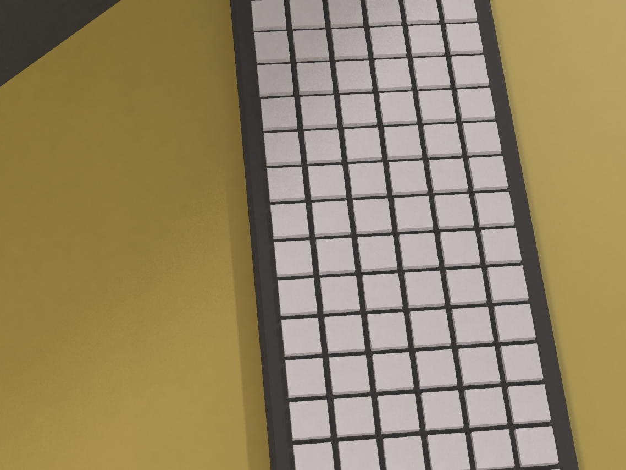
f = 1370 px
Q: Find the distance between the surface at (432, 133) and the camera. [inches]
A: 25.5
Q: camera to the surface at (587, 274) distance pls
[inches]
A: 25.1
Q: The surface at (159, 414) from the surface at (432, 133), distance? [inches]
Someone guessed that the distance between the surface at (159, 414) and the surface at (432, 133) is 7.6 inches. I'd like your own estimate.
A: 7.2
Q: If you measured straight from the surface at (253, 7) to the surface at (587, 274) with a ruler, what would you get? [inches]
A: 8.1
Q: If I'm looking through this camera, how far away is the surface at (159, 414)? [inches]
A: 23.4
